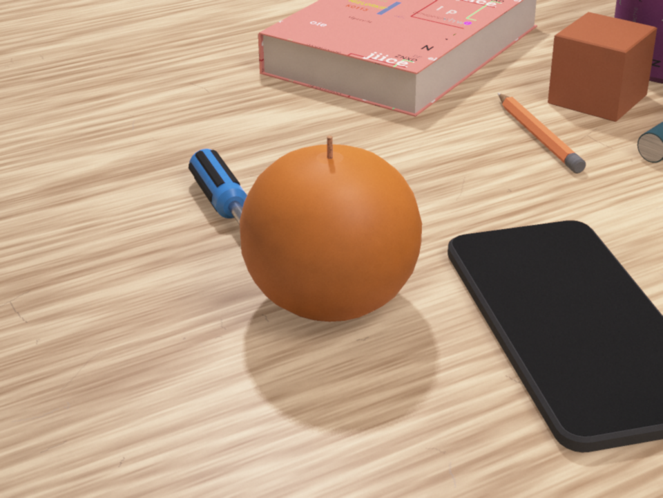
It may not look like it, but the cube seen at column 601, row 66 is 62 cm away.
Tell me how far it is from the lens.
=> 62 cm
